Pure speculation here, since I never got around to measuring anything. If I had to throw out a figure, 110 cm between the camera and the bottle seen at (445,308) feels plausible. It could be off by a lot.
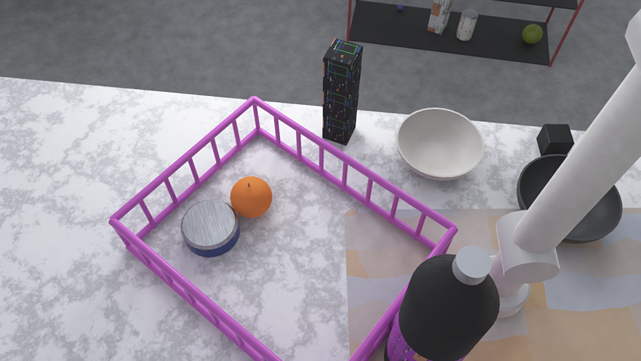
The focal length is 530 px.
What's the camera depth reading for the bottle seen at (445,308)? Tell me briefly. I'd say 47.7 cm.
